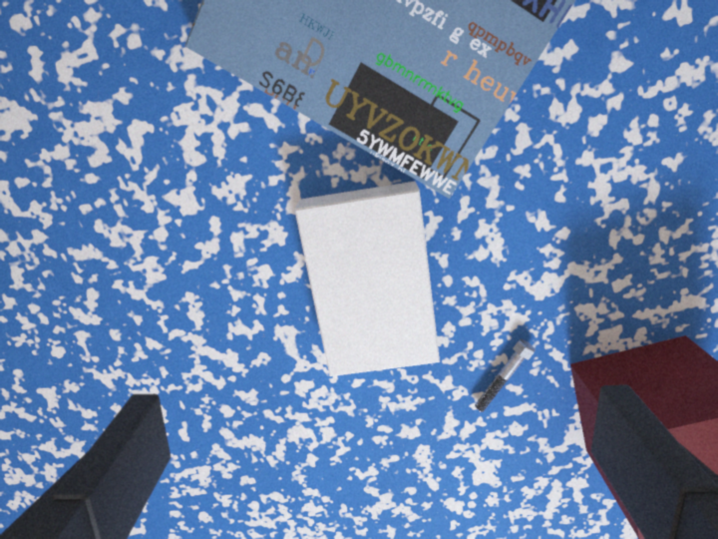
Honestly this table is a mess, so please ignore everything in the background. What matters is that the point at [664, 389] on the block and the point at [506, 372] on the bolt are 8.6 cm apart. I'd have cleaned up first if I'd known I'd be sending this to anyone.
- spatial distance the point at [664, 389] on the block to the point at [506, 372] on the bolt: 8.6 cm
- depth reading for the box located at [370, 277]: 27.5 cm
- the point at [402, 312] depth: 28.3 cm
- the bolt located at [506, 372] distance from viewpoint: 31.4 cm
